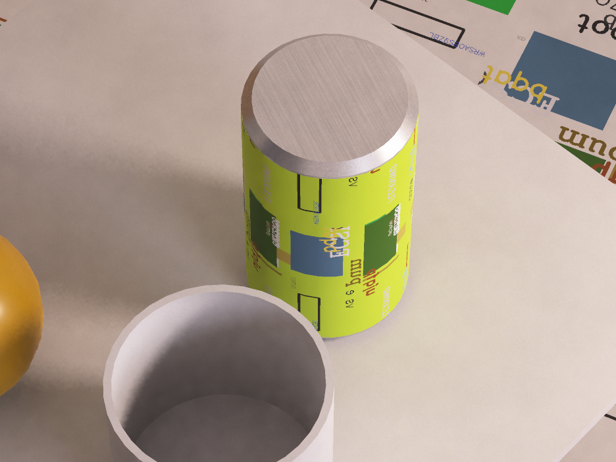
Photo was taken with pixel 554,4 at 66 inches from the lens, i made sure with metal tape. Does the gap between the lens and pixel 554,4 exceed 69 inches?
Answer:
Nope
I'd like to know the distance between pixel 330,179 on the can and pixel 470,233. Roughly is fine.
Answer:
5 inches
